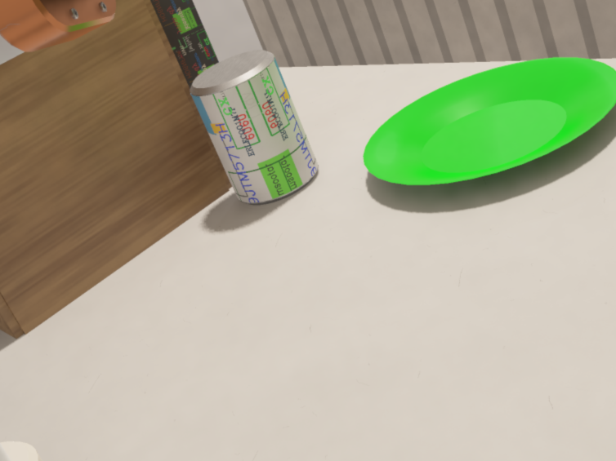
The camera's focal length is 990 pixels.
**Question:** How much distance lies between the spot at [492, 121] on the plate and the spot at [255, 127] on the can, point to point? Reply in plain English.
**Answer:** approx 185 millimeters

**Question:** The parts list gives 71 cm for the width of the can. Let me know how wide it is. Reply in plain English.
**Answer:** That 71 cm doesn't fit this picture. I'd estimate 71 millimeters.

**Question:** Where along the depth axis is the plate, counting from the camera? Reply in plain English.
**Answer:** 775 millimeters from the camera.

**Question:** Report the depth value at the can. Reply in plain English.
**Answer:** Looks like 788 millimeters.

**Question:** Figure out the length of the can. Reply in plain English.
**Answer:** Around 123 millimeters long.

